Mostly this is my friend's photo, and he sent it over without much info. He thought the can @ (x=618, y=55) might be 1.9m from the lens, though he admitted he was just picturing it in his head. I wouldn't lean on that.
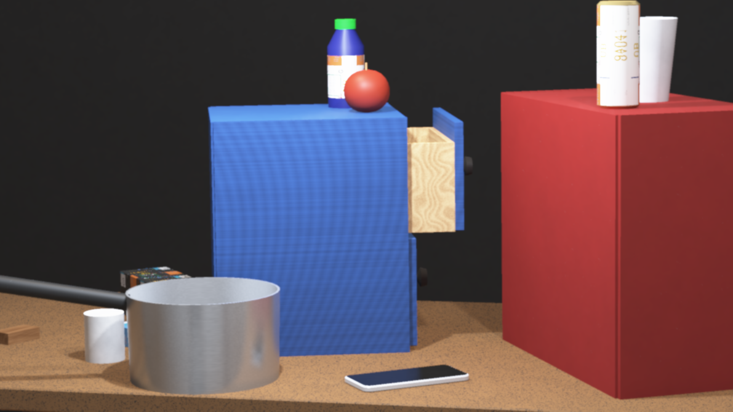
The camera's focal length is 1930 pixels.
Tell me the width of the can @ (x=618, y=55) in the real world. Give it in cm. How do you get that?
Depth ≈ 240.9 cm
Opposite edges: (597, 55), (639, 55)
Apparent size = 639 - 597 = 42 px
Actual size = depth · apparent size / focal length = 240.9 · 42 / 1930 = 5.2 cm
